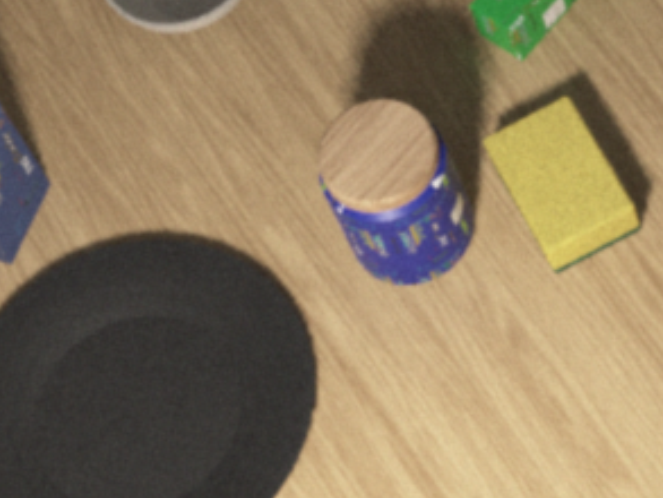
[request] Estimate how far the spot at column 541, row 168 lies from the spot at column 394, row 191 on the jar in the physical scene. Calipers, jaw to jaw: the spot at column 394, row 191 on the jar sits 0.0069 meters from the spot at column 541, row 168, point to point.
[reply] That 0.0069 meters doesn't fit this picture. I'd estimate 0.13 meters.
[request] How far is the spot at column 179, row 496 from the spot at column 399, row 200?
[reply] 0.26 meters
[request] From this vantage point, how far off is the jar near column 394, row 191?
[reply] 2.26 meters
